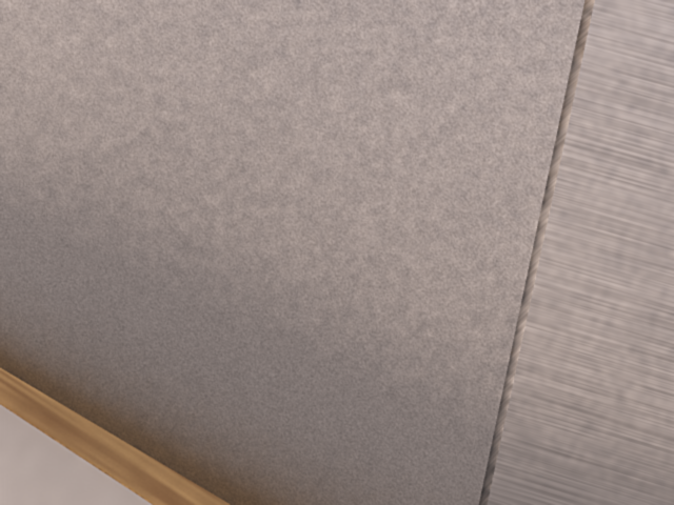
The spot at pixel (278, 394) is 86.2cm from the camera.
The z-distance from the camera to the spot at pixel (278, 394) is 86.2cm.
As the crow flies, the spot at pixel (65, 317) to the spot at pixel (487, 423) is 19.8cm.
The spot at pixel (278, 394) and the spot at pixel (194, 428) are 5.5cm apart.
